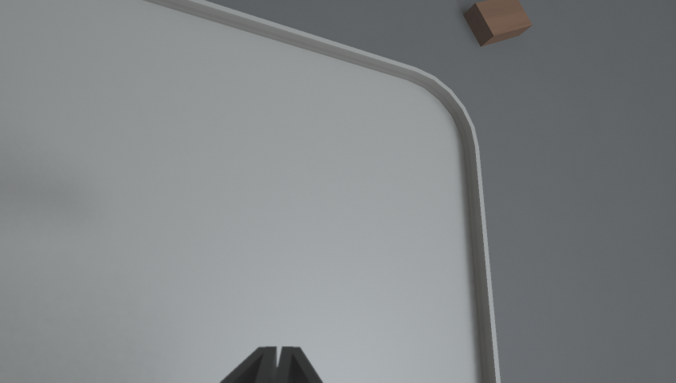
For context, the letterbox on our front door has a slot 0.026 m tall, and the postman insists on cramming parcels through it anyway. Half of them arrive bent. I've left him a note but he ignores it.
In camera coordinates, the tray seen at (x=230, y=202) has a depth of 0.184 m.
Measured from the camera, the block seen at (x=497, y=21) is 0.278 m away.
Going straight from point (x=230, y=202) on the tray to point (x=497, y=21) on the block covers 0.19 m.
